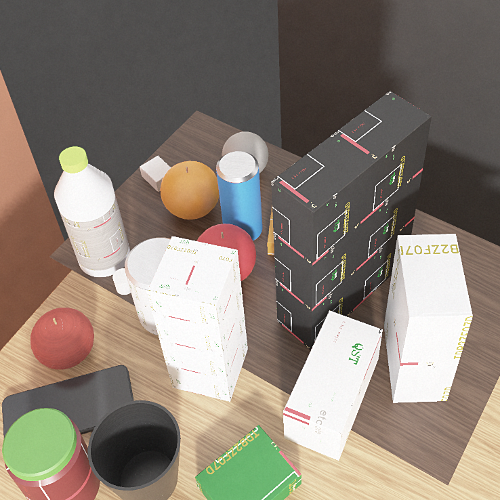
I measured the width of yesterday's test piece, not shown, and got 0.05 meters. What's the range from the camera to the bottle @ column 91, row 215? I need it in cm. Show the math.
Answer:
Actual size ~ 6.6 cm
Edges: (63, 221), (116, 201)
Size in pixels = sqrt((116 - 63)**2 + (221 - 201)**2) = 57 px
Focal length ~ 780 px
Distance = focal length * actual size / size in pixels = 780 * 6.6 / 57 = 90.3 cm
